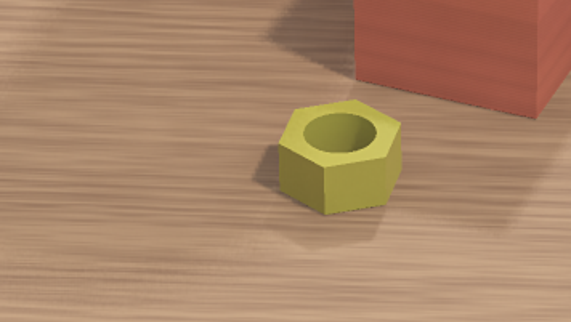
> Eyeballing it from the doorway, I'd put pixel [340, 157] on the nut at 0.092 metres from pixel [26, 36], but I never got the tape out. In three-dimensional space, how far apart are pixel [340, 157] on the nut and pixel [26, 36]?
0.082 metres.
